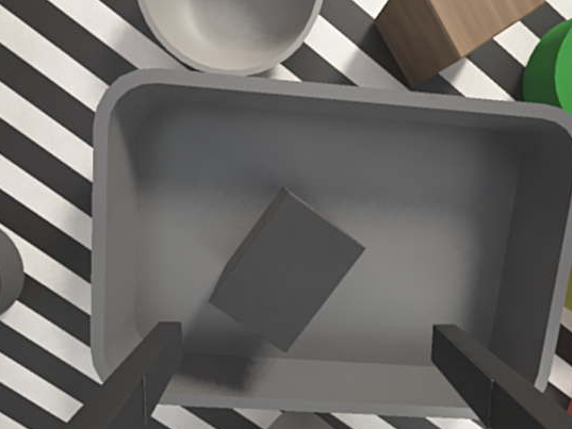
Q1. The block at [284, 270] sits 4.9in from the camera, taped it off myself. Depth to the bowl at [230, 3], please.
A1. around 5.9in

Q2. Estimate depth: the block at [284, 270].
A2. 4.9in

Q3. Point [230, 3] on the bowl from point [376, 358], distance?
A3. around 8.8in

